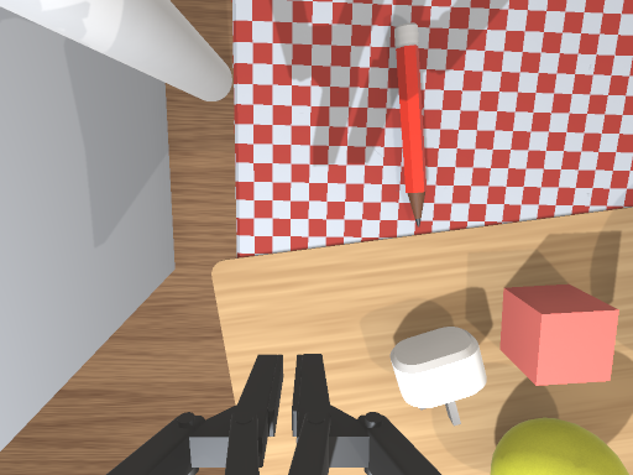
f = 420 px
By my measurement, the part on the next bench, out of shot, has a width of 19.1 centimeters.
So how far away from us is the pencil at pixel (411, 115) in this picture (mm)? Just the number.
201

